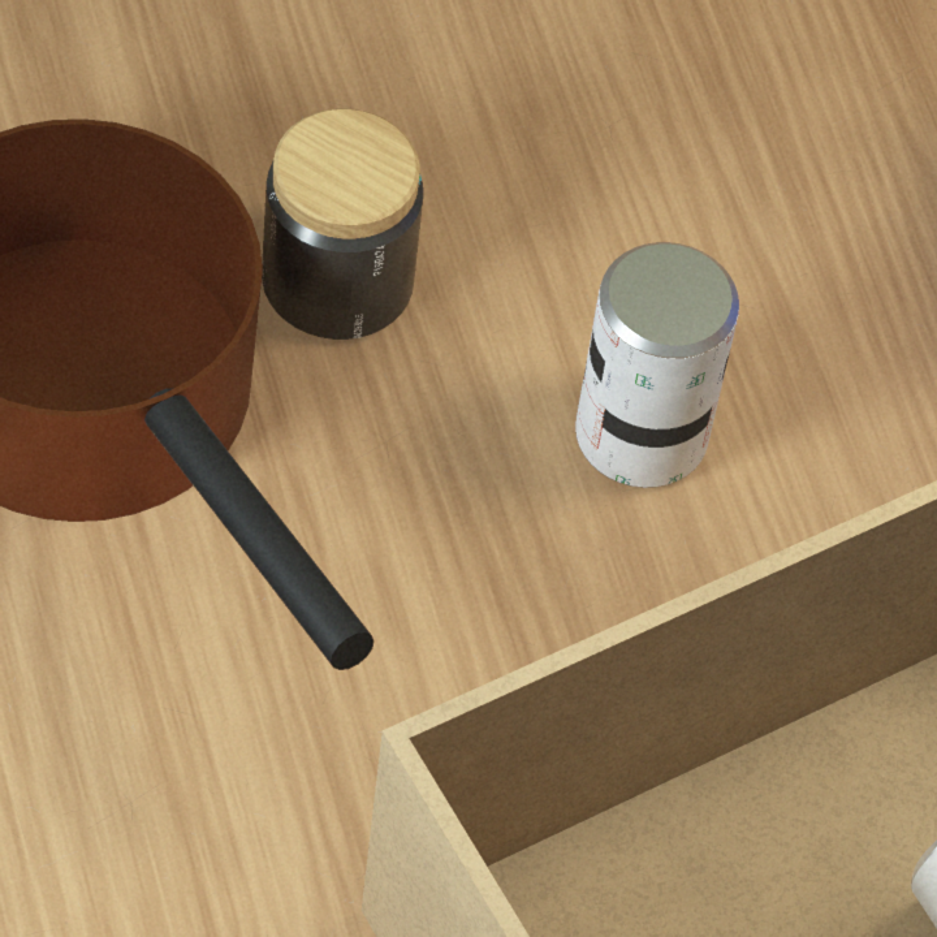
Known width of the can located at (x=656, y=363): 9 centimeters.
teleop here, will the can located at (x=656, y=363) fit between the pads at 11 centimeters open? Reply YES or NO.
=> YES
